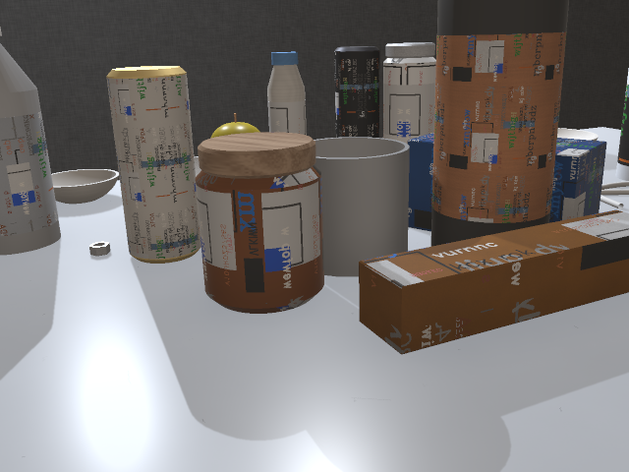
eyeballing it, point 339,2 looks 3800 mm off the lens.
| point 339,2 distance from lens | 3442 mm. |
